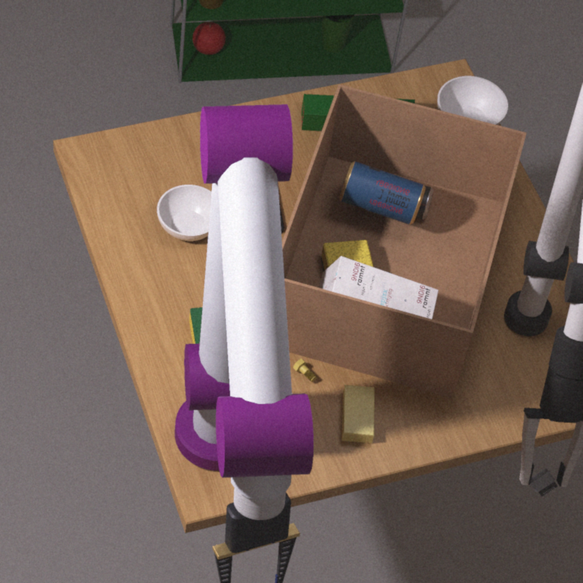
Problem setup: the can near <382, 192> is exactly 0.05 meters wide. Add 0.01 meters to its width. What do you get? 0.06 meters
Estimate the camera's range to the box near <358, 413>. approximately 2.04 meters
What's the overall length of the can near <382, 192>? approximately 0.09 meters
